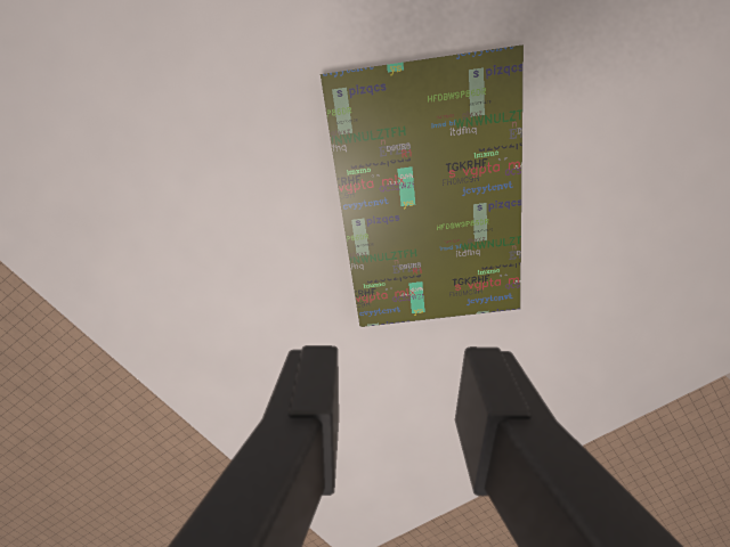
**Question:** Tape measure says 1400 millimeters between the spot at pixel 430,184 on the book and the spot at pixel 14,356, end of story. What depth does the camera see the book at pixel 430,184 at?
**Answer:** The camera is 294 millimeters from the book at pixel 430,184.

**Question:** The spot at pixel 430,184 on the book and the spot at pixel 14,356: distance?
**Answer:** Based on your figure, 1400 millimeters.

